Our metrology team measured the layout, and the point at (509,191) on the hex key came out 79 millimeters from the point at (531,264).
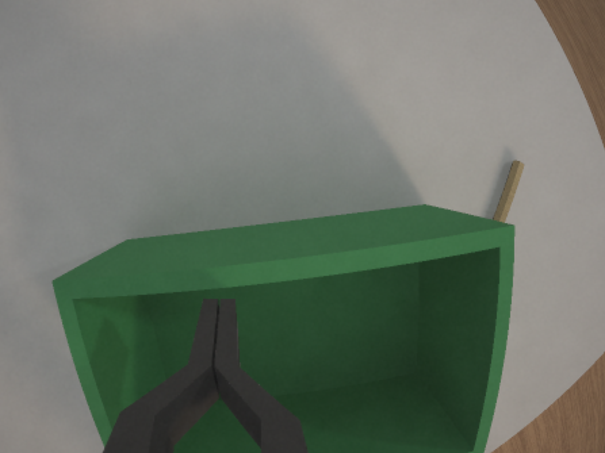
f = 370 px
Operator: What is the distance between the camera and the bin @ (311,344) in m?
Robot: 0.279 m
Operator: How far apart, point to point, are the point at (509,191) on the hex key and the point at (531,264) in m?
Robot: 0.079 m
